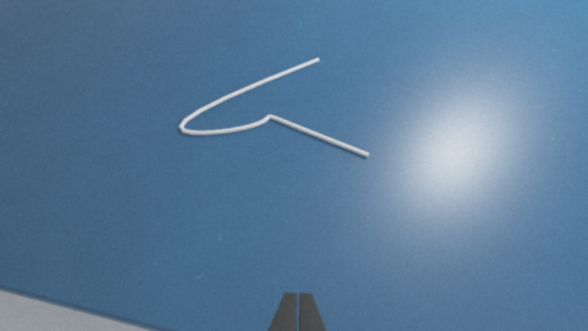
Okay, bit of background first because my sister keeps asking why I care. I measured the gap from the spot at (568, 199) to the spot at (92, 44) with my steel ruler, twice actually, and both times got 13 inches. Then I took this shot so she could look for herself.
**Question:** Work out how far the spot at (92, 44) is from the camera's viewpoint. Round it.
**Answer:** The spot at (92, 44) has a depth from the camera of 10 inches.

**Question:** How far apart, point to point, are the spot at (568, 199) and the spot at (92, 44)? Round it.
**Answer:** From the spot at (568, 199) to the spot at (92, 44) it is 13 inches.

